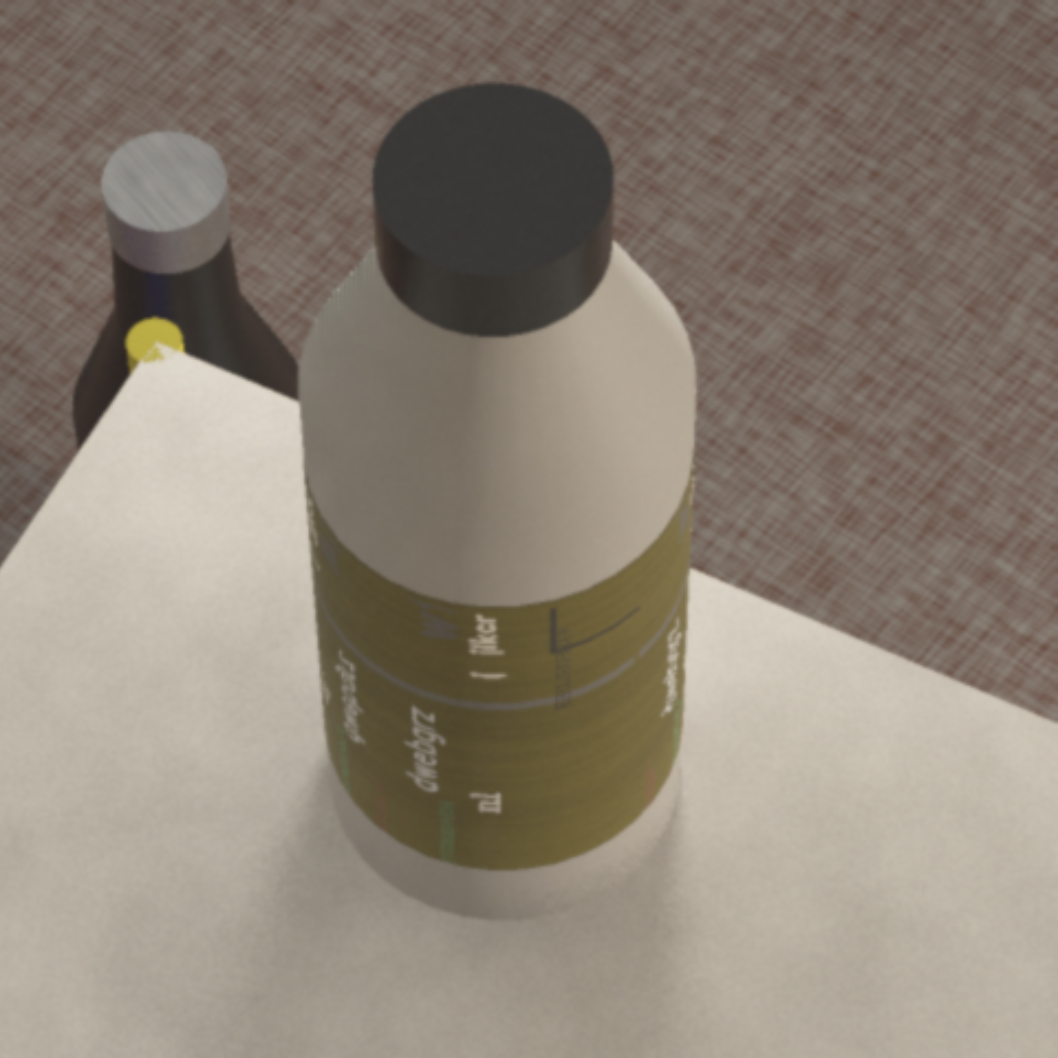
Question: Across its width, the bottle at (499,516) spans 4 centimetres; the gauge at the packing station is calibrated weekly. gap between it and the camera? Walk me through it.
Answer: Physical span ≈ 4.0 cm (given)
Edges: (307, 502), (691, 502)
Span in pixels = 691 − 307 = 384 px
Focal length ≈ 4840 px
Distance = focal length × physical span ÷ span in pixels = 4840 × 4.0 ÷ 384 = 50.4 cm
